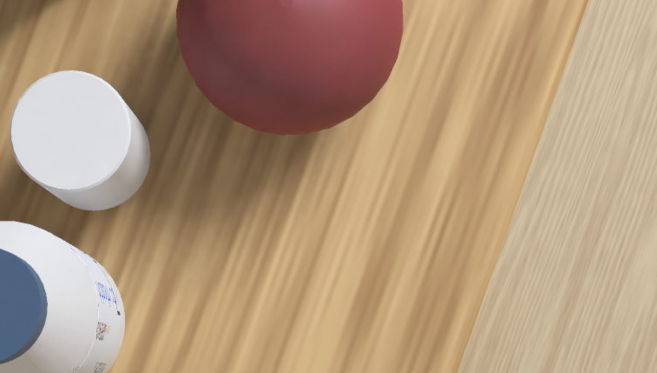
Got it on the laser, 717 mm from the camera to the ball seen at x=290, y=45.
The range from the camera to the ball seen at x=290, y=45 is 717 mm.
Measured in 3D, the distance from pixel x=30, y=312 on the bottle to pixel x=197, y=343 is 138 mm.
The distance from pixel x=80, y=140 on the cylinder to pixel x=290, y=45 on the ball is 71 mm.
